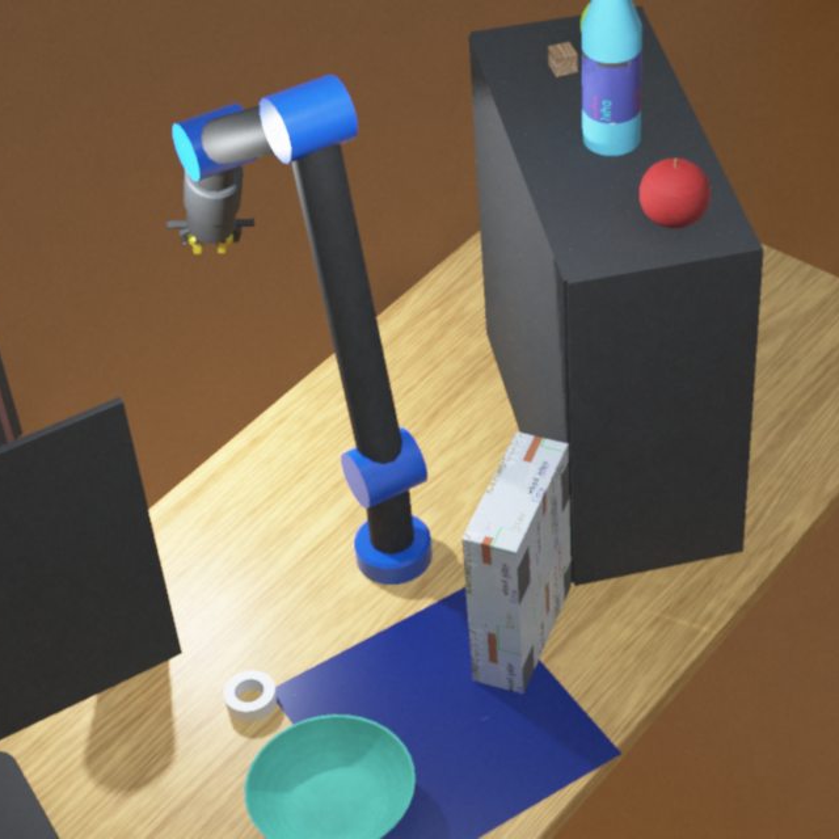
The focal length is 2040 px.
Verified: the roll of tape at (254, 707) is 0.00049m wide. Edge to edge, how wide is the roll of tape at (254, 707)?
Roughly 0.05m. The 0.00049m figure must have the wrong number or unit.
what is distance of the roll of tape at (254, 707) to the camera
~2.14m
